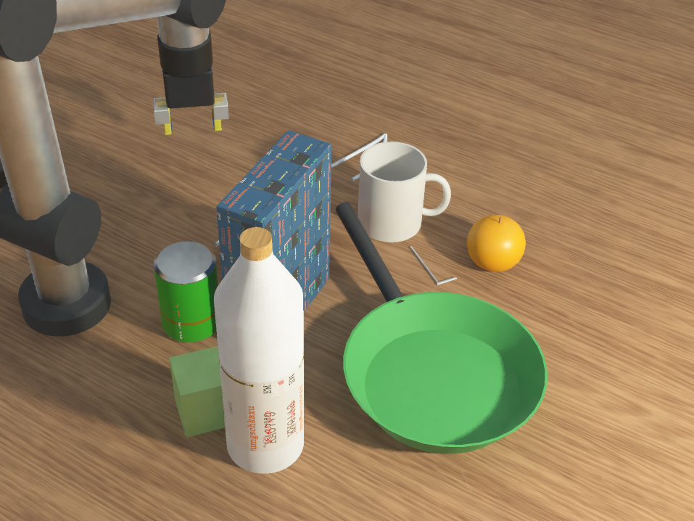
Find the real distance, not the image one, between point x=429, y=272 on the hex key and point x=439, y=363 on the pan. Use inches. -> about 6.4 inches
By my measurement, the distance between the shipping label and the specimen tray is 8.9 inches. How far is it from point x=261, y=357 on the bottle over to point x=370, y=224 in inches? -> about 17.7 inches
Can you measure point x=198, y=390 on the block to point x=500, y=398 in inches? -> about 14.2 inches
